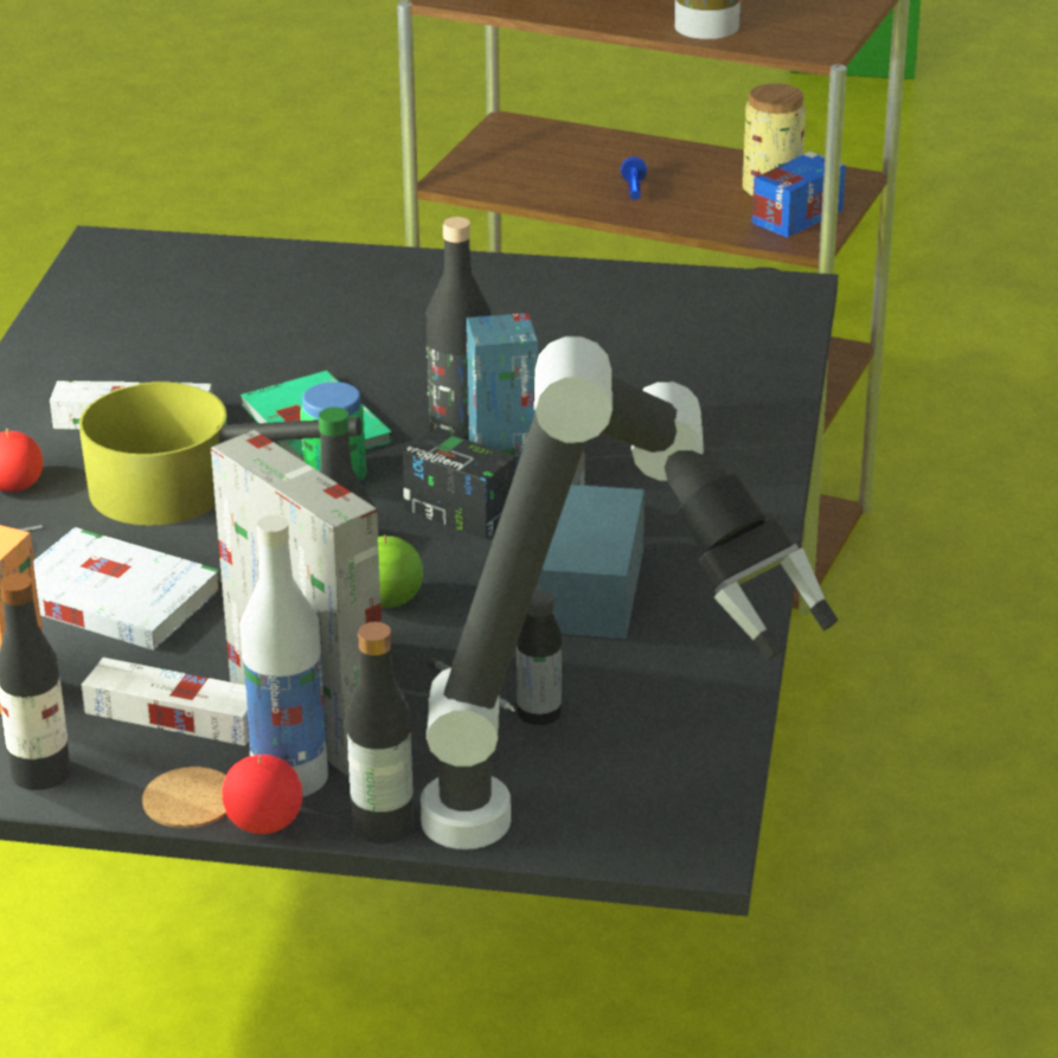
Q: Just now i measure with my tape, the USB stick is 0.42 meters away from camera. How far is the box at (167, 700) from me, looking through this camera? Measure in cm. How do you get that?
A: True size ≈ 6.0 cm
Edge pixels: (162, 727), (173, 672)
Size in the image = √((173 - 162)² + (727 - 672)²) = 56 px
Focal length ≈ 2720 px
Depth = focal length · true size / size in the image = 2720 · 6.0 / 56 = 291.4 cm
